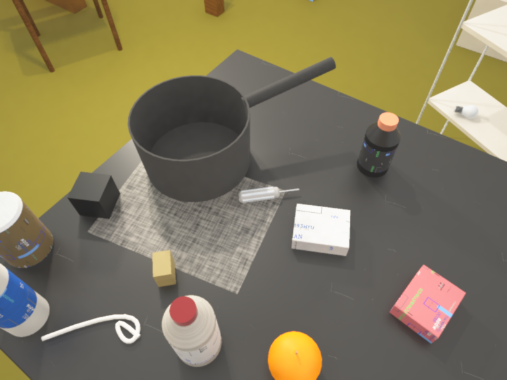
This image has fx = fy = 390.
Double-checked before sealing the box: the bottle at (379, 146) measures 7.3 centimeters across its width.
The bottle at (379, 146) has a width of 7.3 centimeters.
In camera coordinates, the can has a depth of 73.7 centimeters.
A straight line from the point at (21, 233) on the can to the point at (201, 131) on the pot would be 47.2 centimeters long.
